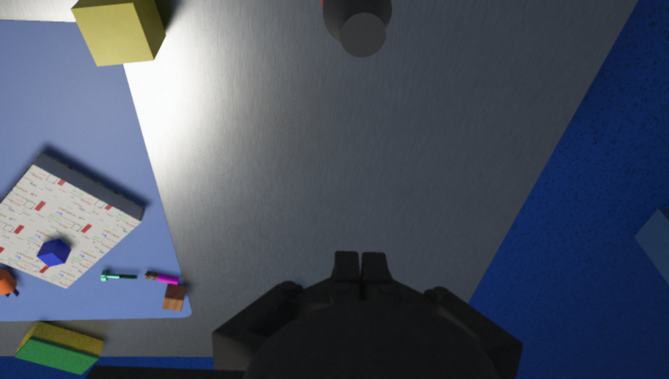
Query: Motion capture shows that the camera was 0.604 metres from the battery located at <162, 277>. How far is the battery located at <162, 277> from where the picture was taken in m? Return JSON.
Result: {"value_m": 0.604}
